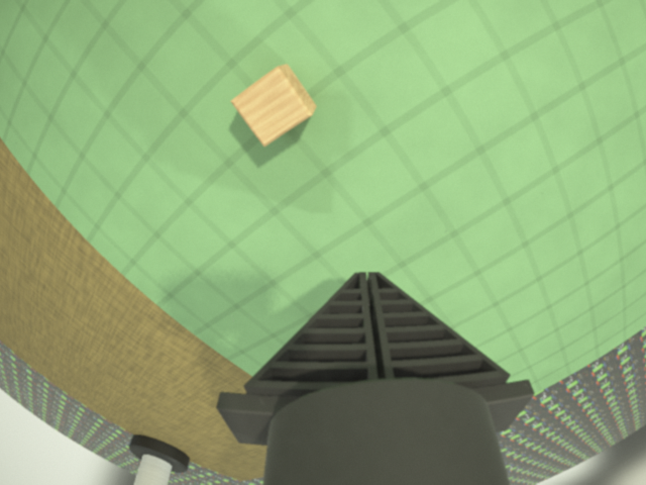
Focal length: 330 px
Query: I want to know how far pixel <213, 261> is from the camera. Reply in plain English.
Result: Seen from the camera, pixel <213, 261> lies at a depth of 17.8 centimeters.
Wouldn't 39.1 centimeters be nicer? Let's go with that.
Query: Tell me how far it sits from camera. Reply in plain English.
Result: Seen from the camera, pixel <213, 261> lies at a depth of 17.8 centimeters.
